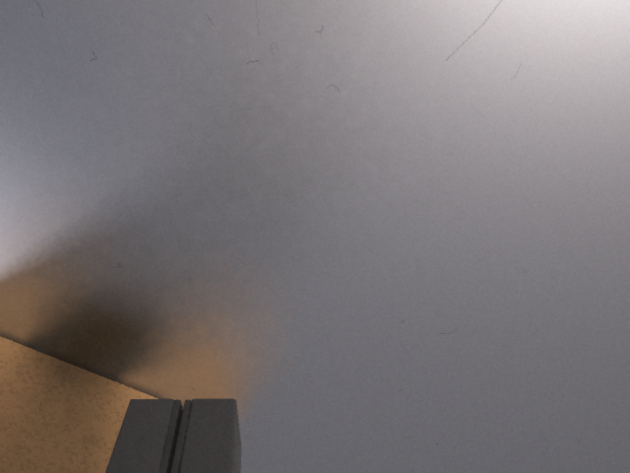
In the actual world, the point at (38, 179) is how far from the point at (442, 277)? 12.1 cm
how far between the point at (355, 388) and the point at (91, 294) 9.4 cm
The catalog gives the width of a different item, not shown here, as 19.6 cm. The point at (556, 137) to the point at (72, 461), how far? 16.5 cm
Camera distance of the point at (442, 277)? 17 cm
